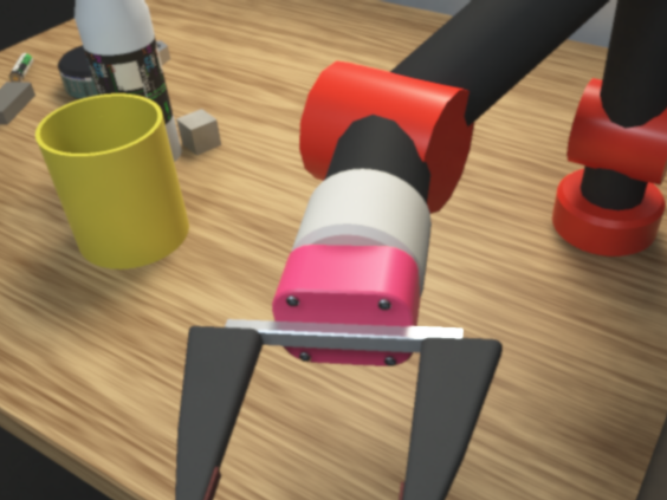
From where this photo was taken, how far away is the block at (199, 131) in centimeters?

66.5

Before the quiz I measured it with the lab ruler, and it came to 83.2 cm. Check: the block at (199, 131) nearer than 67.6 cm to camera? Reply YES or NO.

NO

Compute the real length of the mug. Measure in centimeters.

17.1

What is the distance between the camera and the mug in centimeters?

63.3

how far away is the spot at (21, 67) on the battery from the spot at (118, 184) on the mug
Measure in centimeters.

50.8

